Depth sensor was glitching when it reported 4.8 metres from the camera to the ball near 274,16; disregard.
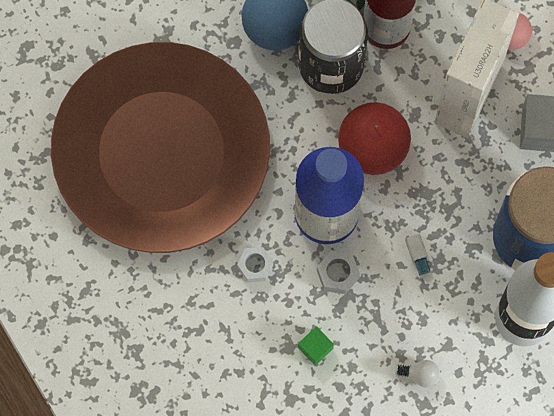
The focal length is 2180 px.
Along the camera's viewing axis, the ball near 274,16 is 2.24 metres out.
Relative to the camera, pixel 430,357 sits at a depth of 2.22 metres.
